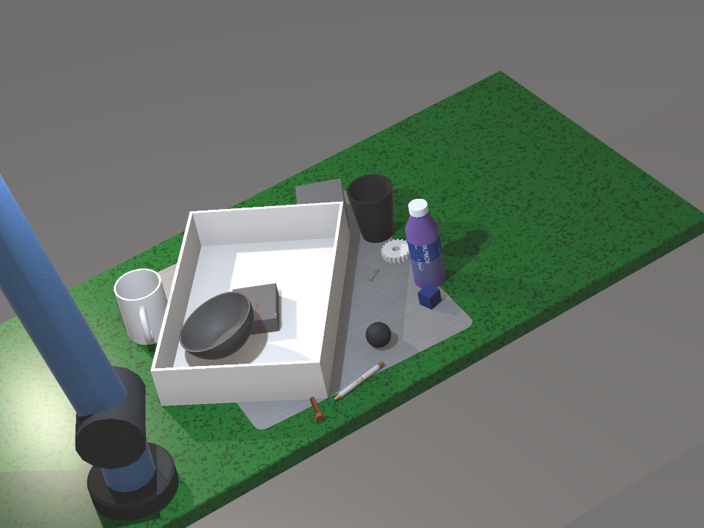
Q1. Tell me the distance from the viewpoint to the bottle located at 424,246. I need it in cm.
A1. 283

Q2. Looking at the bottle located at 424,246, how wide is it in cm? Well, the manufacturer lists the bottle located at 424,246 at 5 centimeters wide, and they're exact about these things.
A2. 5

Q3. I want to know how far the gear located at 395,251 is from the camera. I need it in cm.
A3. 286

